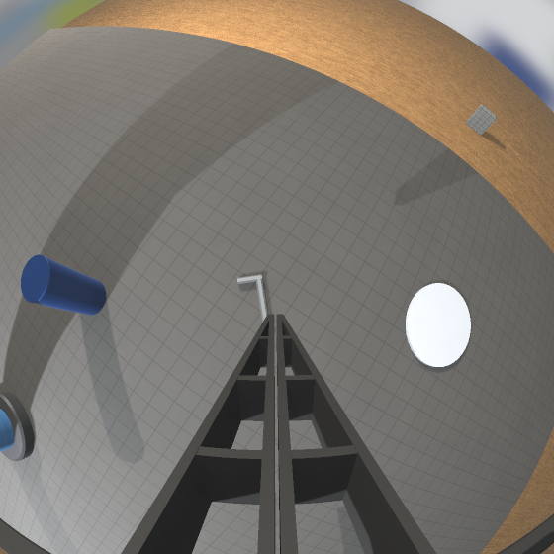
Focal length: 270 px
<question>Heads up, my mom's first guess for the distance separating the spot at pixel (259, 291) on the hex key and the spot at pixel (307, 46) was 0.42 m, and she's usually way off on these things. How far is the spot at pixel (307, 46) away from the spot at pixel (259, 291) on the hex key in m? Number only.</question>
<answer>2.091</answer>
